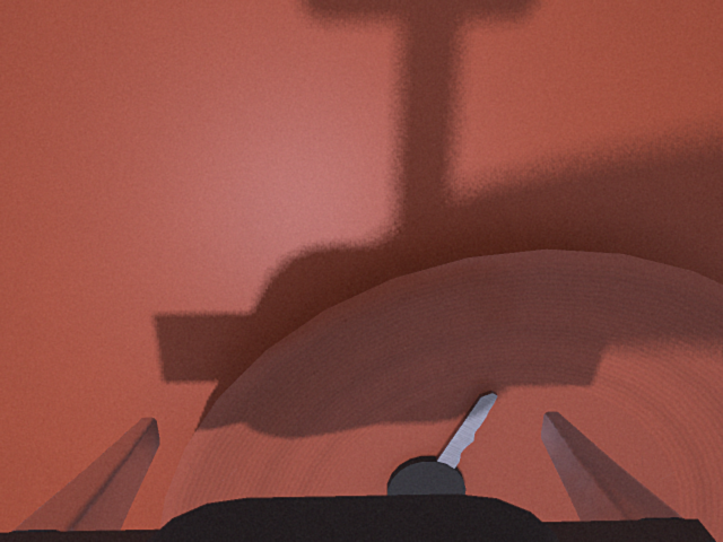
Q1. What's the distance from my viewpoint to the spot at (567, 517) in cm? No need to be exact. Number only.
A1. 18

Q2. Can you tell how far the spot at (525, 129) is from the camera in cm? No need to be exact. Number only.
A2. 14

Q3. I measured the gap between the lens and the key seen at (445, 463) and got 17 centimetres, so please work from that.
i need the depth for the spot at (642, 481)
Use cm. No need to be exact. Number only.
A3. 18

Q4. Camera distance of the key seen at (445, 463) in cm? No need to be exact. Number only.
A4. 17

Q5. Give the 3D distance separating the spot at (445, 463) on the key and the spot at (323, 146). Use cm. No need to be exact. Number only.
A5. 11

